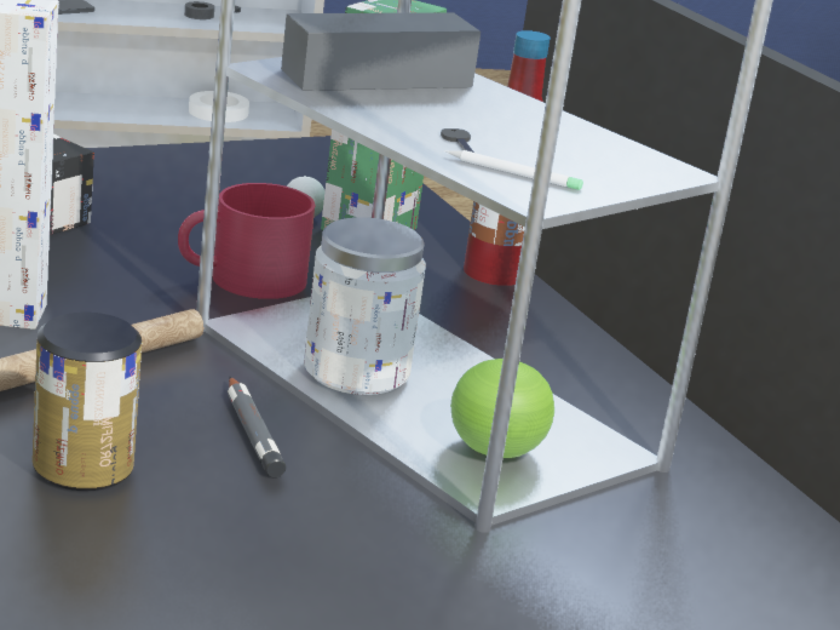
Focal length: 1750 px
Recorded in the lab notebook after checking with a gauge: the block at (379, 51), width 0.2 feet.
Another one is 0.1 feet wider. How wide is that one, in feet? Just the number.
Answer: 0.3
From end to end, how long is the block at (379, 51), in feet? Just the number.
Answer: 0.5
